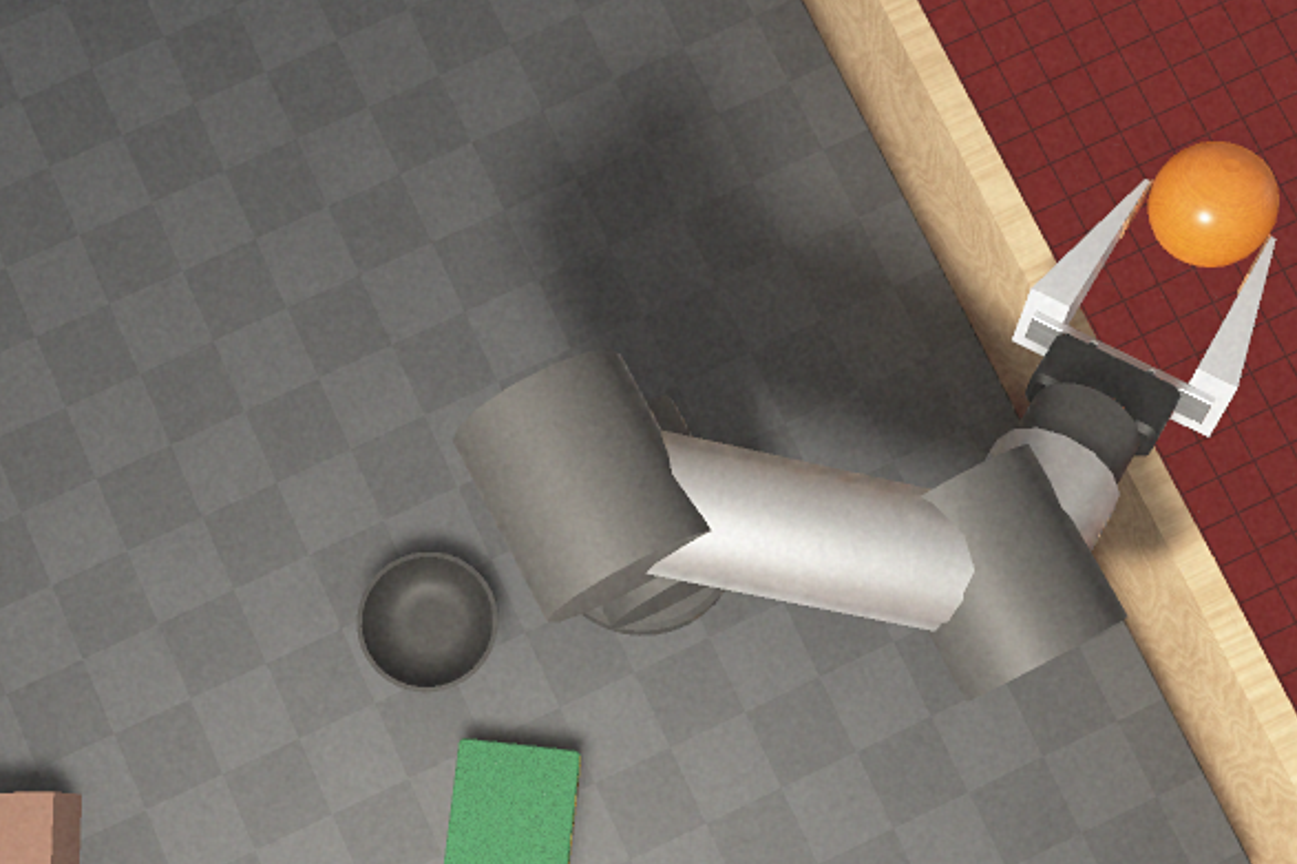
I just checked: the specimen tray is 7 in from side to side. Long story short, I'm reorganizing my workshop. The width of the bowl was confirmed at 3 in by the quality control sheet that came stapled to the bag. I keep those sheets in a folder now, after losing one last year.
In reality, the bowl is 3 in wide.
